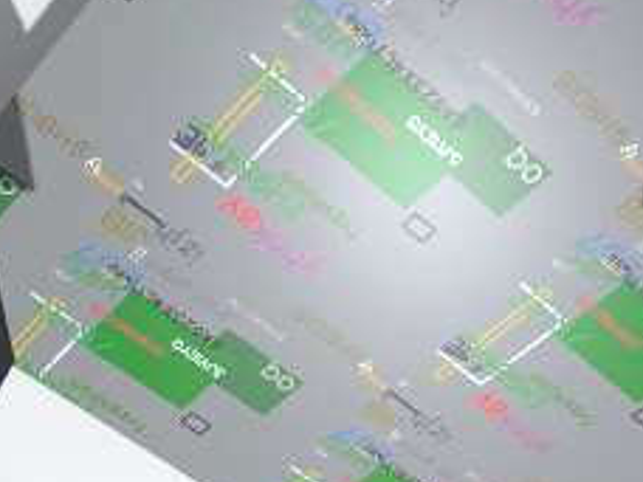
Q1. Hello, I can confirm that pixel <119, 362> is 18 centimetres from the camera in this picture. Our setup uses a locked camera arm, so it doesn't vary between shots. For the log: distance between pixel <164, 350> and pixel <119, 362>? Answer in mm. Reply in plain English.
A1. Straight line: 11mm.

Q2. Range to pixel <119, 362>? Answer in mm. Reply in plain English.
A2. 180mm.

